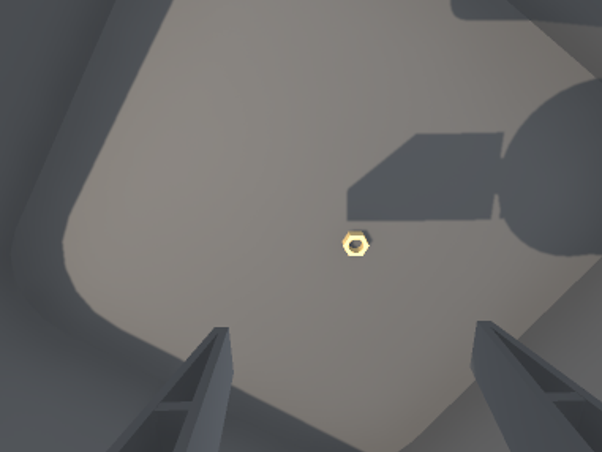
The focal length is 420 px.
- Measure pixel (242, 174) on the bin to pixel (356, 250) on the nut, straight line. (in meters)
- ~0.058 metres
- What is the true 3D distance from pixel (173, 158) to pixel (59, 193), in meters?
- ~0.051 metres
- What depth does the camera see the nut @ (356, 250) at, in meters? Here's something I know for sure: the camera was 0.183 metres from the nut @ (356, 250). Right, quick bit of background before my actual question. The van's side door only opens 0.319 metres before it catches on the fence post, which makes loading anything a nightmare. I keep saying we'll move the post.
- 0.183 metres
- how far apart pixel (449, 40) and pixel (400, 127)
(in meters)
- ~0.035 metres
